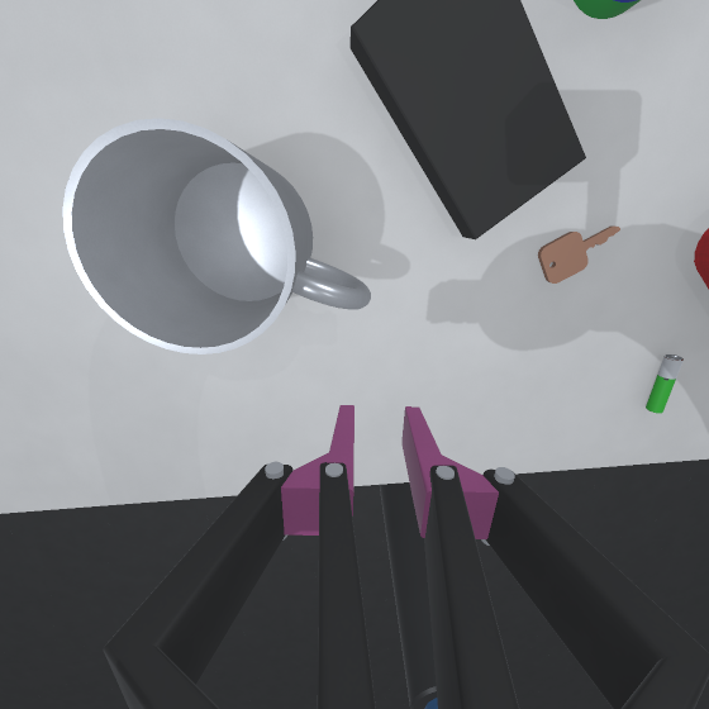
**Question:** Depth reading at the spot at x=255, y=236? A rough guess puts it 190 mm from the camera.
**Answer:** 201 mm

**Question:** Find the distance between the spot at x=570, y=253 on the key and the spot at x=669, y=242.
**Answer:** 65 mm

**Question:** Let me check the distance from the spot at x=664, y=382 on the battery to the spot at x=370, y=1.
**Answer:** 301 mm

